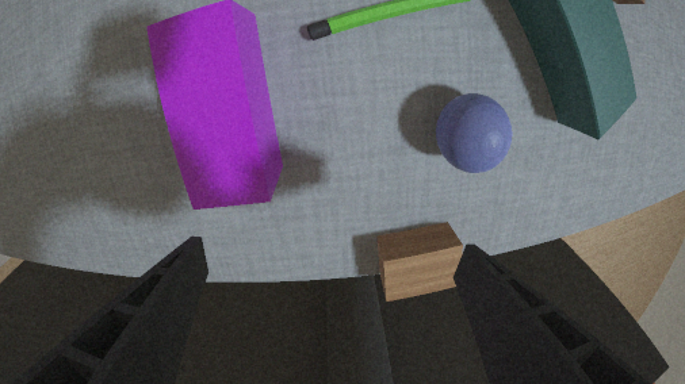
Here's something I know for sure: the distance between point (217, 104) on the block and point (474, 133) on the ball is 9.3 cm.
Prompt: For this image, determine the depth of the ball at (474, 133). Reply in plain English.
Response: Depth: 10.1 cm.

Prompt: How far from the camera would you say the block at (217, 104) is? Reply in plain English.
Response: It's 8.6 cm away.

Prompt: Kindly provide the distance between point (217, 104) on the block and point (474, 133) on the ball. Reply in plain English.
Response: From what you told me, 9.3 cm.

